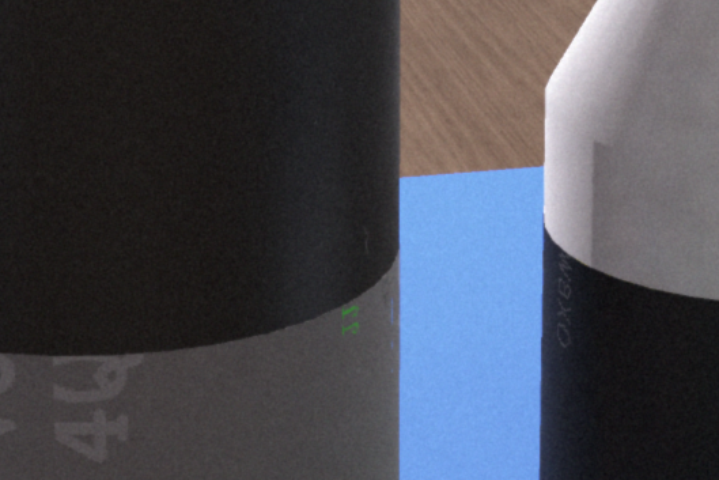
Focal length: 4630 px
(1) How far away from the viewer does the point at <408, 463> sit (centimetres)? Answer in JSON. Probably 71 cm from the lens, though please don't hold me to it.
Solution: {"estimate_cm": 88.7}
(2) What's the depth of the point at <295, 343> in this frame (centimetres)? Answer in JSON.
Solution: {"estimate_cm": 54.4}
